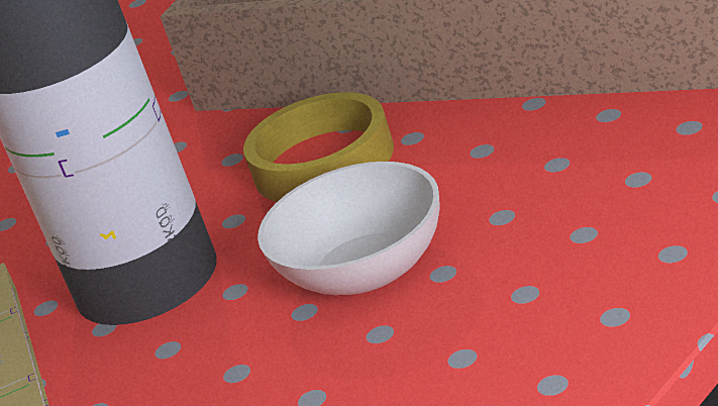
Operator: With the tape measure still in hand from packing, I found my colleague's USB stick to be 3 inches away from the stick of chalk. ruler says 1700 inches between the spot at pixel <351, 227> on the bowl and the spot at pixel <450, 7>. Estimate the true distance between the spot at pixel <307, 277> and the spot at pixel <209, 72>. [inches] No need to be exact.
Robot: 12 inches
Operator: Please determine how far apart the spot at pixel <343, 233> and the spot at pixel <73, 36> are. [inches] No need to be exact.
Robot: 8 inches
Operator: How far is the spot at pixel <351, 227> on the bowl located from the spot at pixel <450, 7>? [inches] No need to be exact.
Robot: That 1700 inches doesn't fit this picture. I'd estimate 6 inches.
